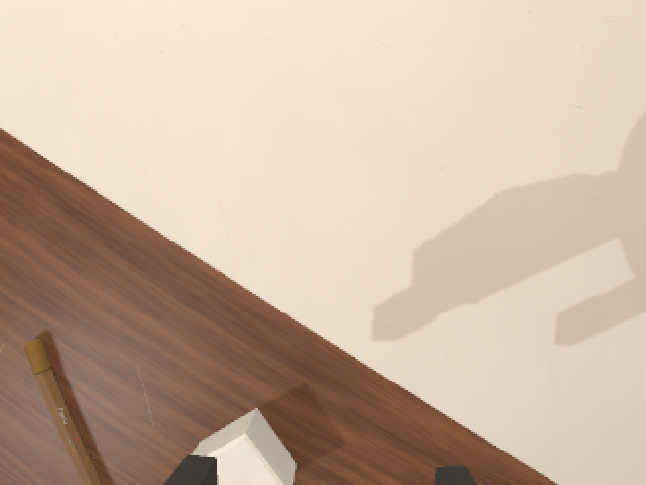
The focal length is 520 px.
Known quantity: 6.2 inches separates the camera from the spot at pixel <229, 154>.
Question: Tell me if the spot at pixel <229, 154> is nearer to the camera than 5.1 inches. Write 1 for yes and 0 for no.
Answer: 0

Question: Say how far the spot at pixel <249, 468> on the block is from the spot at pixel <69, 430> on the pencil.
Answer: around 2.7 inches

